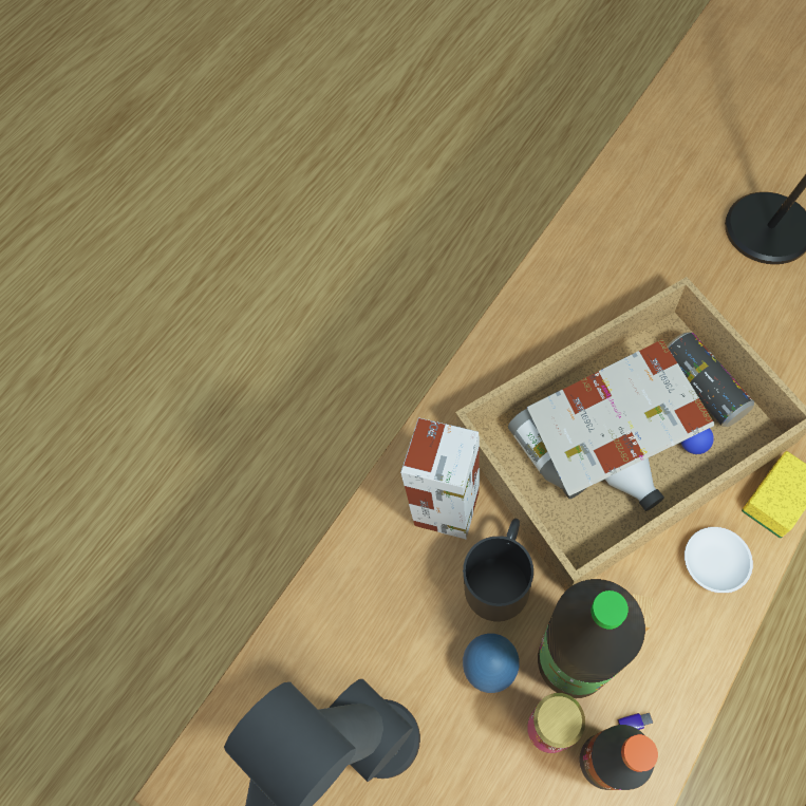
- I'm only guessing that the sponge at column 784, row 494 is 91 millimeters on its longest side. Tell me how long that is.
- 99 millimeters
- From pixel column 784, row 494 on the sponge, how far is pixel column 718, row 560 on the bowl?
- 117 millimeters
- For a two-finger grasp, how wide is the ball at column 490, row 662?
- 64 millimeters
